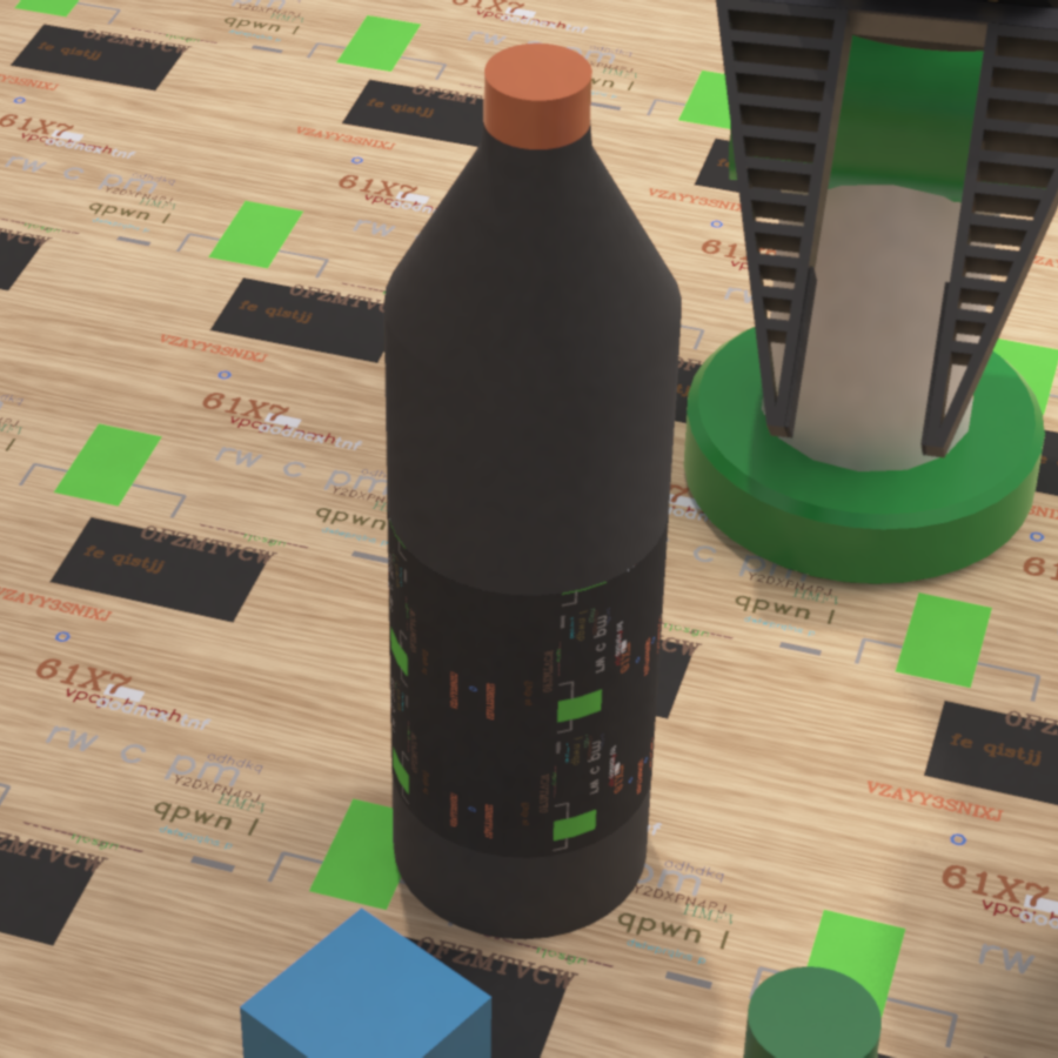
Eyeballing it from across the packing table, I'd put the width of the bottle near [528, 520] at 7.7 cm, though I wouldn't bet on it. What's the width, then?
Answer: ~8.6 cm
